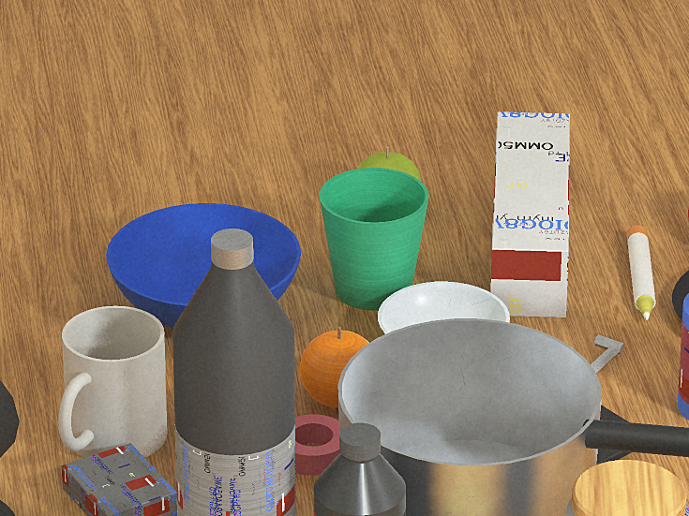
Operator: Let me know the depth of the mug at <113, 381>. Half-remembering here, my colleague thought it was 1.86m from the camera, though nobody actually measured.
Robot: About 3.02m.
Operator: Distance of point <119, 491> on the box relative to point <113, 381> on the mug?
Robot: About 0.09m.
